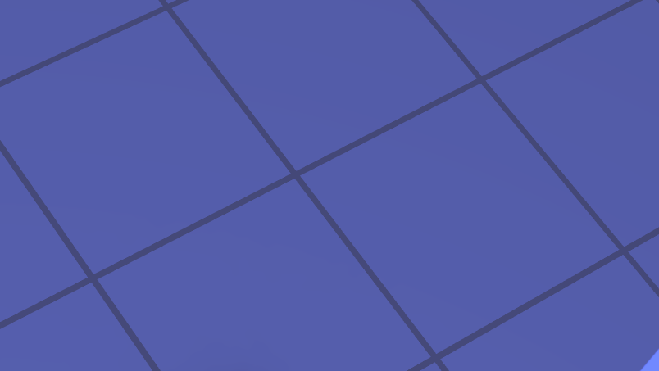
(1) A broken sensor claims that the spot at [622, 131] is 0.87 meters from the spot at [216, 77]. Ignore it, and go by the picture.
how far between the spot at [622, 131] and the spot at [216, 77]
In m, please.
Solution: about 0.08 meters
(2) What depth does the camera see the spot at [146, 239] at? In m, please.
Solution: about 0.37 meters
